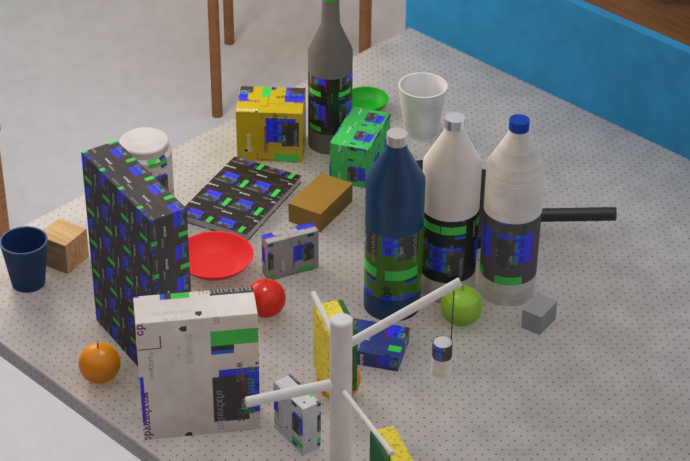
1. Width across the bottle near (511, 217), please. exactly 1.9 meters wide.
It looks closer to 0.09 meters, so I'd double-check that 1.9 meters.
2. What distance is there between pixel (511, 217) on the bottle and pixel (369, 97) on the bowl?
I'd say 0.65 meters.
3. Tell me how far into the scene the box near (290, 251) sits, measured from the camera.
The camera is 2.8 meters from the box near (290, 251).
